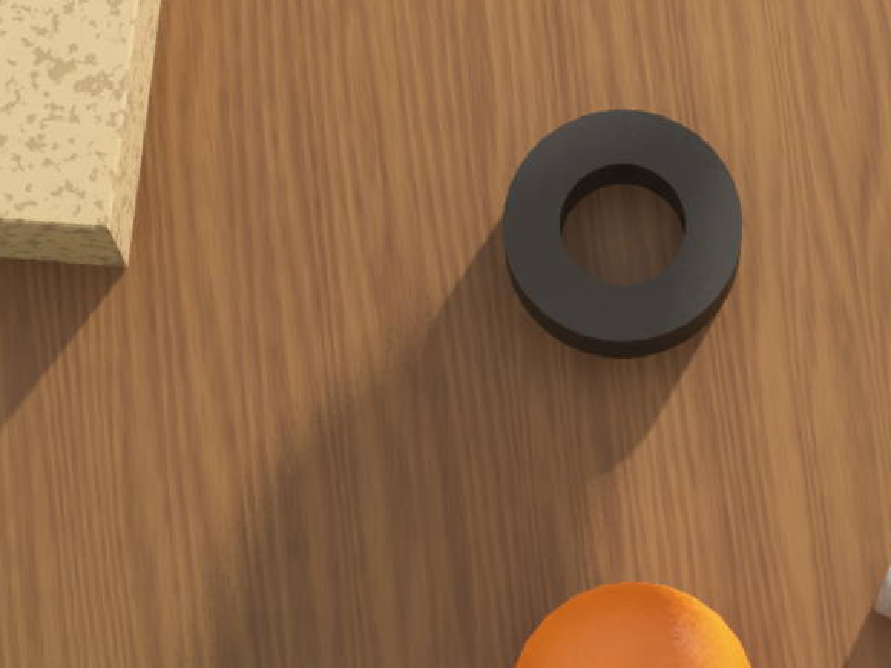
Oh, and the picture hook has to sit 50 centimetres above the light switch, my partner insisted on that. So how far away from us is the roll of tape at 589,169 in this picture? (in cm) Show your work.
Physical span ≈ 6.0 cm
Endpoints: (503, 233), (741, 233)
Span in pixels = 741 - 503 = 238 px
Focal length ≈ 3890 px
Depth = focal length * physical span / span in pixels = 3890 * 6.0 / 238 = 98.1 cm
